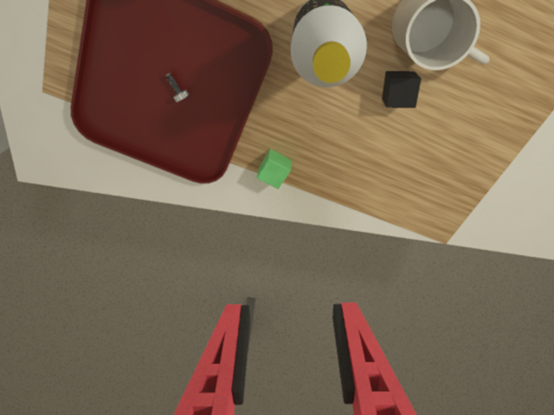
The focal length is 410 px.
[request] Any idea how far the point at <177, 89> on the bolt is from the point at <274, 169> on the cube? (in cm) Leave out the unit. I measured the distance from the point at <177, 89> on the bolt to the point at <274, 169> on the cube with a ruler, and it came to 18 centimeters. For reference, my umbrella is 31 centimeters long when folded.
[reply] 18
